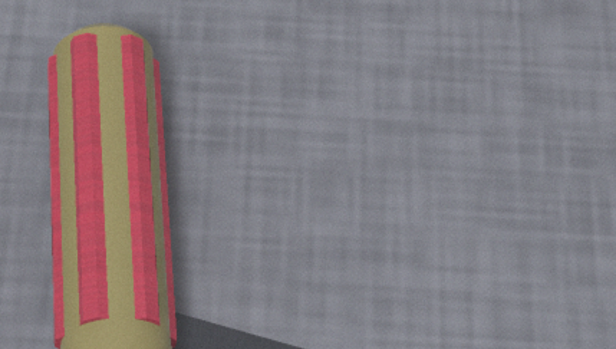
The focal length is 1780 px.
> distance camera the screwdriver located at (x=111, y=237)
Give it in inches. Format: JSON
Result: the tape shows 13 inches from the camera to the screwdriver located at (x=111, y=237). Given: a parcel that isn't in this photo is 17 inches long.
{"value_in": 13}
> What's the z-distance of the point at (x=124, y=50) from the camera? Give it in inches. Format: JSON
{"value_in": 13.9}
